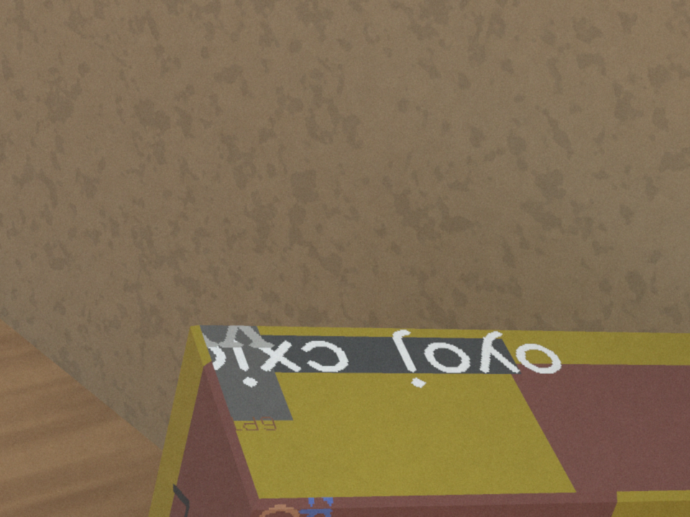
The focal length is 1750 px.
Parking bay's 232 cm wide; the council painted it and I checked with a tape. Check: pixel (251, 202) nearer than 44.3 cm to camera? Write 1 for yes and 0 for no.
1
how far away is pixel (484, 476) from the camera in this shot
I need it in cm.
18.7 cm.
